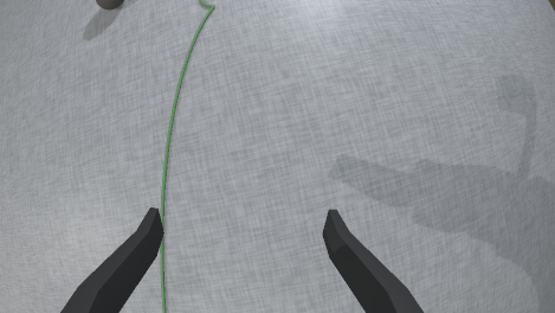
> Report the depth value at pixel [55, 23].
Around 24.5 centimetres.
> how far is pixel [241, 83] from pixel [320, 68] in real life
Around 7.3 centimetres.
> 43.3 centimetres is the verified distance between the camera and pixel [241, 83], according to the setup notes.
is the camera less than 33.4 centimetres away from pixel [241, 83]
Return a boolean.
False
